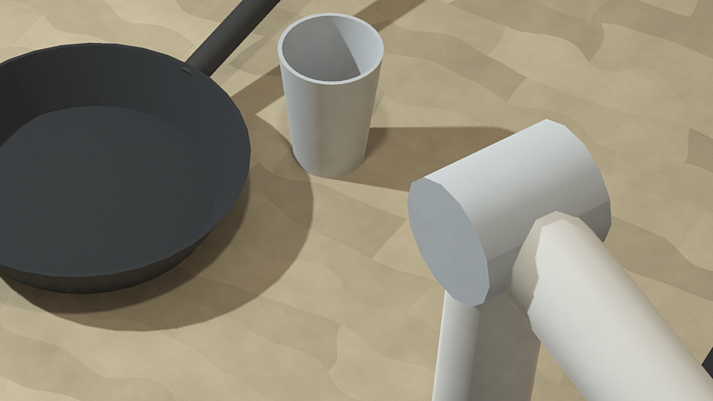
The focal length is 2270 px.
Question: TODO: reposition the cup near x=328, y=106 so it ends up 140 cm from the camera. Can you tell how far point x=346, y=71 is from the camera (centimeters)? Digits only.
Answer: 170

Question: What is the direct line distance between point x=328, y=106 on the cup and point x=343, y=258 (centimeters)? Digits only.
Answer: 11

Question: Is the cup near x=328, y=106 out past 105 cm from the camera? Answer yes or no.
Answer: yes

